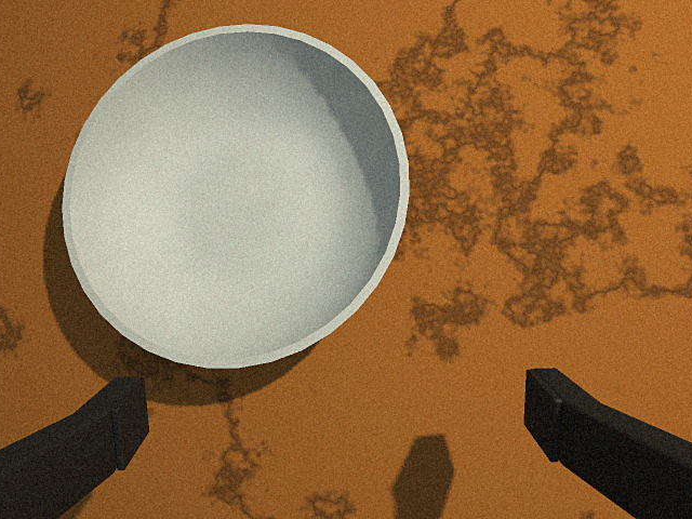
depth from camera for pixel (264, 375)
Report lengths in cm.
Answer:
About 20.6 centimetres.
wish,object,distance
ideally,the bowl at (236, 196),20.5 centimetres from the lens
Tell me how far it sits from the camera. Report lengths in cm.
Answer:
It's 21.6 centimetres away.
